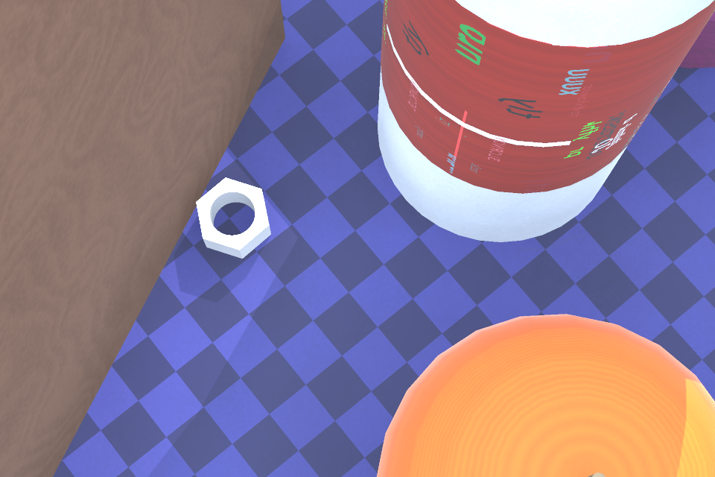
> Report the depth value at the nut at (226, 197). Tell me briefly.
Looks like 0.297m.
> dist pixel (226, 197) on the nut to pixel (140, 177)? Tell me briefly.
The distance is about 0.049m.
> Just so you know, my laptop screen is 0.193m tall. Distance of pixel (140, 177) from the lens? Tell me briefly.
0.249m.
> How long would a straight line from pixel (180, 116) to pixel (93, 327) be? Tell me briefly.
Straight line: 0.049m.
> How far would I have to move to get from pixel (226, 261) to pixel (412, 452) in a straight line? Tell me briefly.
Around 0.086m, point to point.
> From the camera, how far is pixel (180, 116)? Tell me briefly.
About 0.257m from the camera.
